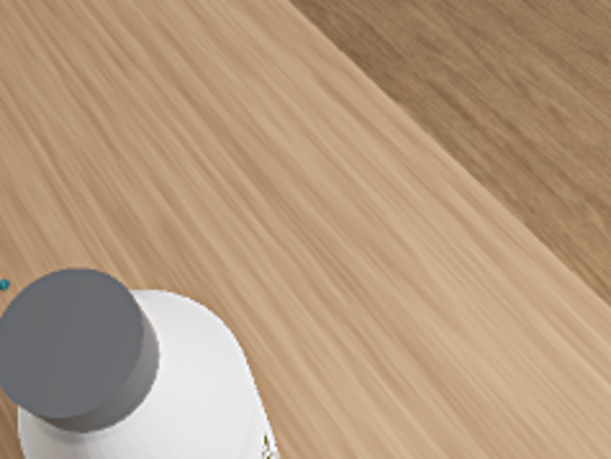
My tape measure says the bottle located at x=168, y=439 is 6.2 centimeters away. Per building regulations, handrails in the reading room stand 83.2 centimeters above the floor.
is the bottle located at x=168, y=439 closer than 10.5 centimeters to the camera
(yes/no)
Yes.

